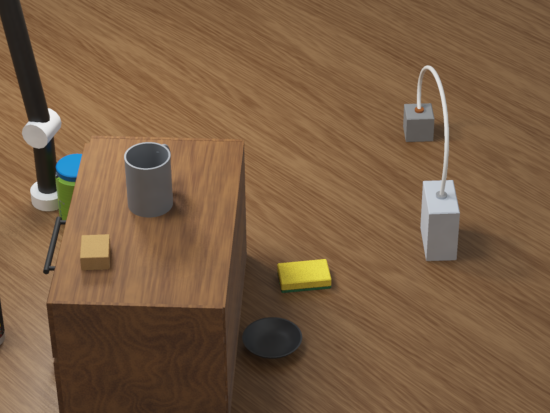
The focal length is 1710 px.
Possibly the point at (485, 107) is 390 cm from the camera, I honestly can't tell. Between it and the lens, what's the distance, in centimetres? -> 370 cm
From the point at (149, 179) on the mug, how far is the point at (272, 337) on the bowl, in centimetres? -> 41 cm
